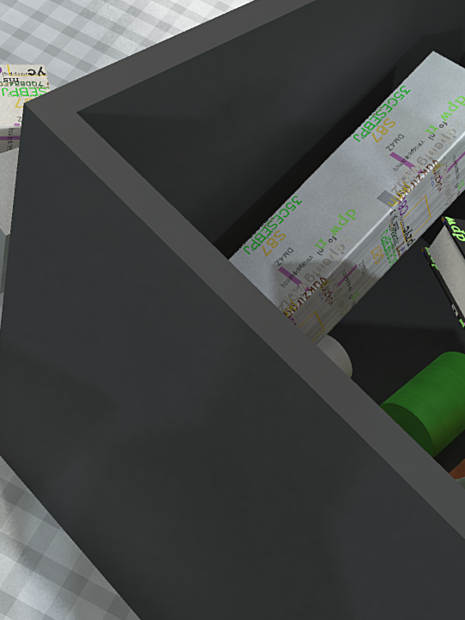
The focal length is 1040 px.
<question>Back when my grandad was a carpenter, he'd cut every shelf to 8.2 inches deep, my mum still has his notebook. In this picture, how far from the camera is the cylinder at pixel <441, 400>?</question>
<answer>20.5 inches.</answer>
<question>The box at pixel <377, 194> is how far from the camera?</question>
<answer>17.7 inches.</answer>
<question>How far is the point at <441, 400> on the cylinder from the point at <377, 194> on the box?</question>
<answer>5 inches.</answer>
